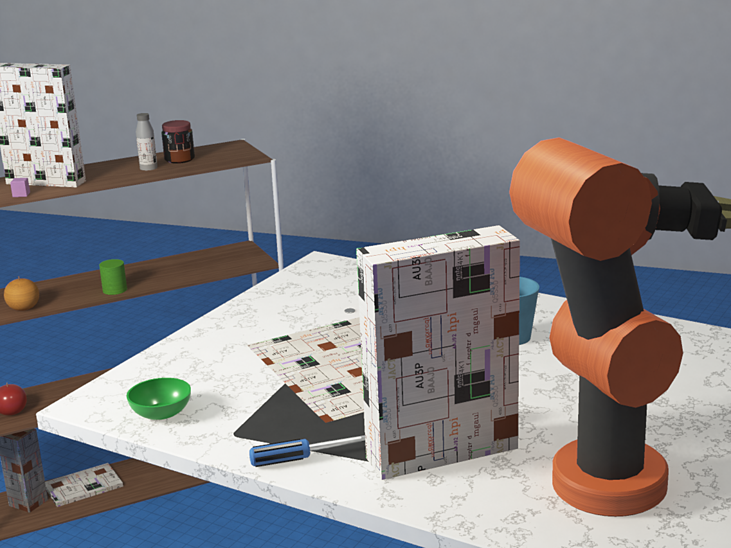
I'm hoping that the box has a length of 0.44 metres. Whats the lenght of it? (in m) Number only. 0.3
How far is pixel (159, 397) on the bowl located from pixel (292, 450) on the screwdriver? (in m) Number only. 0.28
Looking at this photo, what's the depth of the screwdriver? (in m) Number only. 1.57
